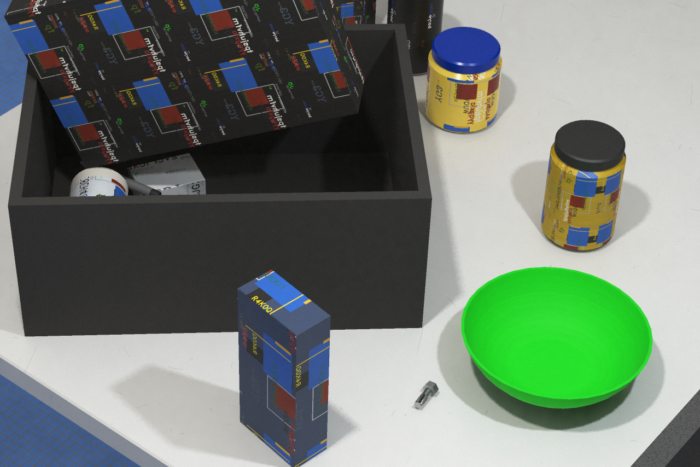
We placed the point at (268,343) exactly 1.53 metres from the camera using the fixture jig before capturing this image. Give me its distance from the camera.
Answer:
1.53 metres
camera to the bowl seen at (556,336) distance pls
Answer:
1.74 metres
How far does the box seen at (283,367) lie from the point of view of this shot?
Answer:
1.53 metres
